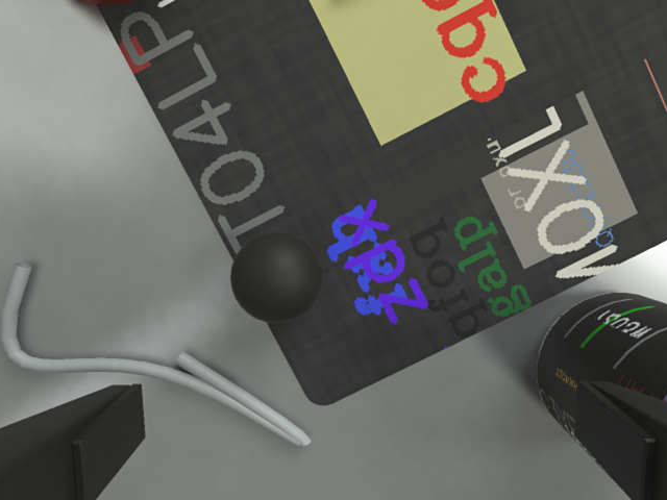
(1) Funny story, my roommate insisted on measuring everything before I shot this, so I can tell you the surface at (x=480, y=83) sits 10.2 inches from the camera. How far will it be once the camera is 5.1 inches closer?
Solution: That would be 5.1 inches.
